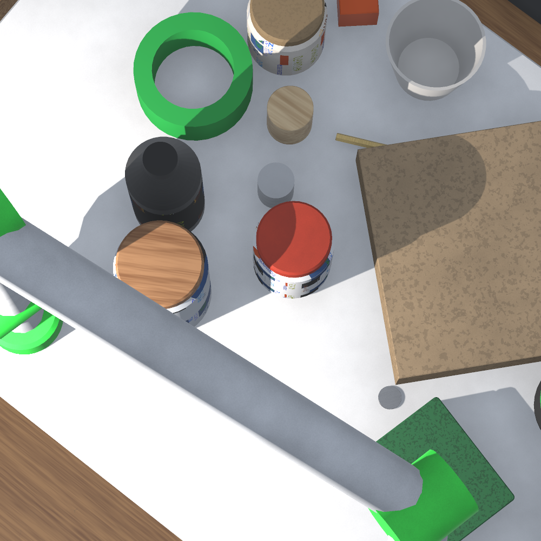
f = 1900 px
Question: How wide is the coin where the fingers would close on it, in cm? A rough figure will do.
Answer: 2 centimetres.

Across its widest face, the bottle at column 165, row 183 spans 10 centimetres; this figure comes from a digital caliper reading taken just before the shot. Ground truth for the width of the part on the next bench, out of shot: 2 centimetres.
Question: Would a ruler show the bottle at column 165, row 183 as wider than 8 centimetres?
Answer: Yep.

